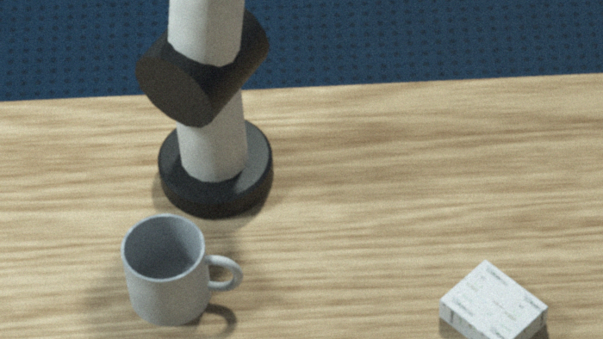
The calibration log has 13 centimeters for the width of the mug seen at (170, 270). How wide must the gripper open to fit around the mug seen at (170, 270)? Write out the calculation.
Physical size = 13.0 cm (your figure)
No estimate is needed, so the answer is 13.0 cm.
